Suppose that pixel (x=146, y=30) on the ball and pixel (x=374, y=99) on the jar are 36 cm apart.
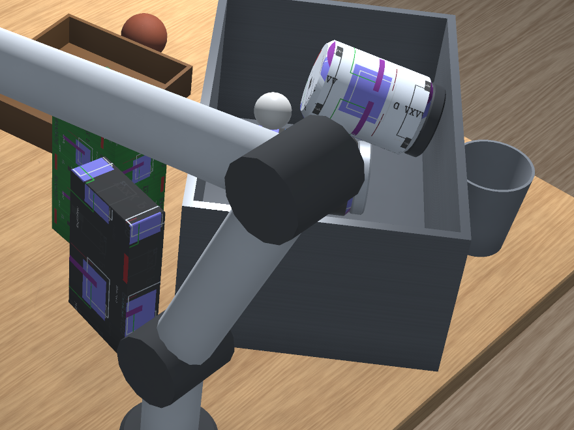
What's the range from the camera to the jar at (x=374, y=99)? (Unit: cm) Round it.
144 cm.
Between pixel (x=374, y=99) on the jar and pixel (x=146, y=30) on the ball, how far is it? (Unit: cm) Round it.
36 cm.
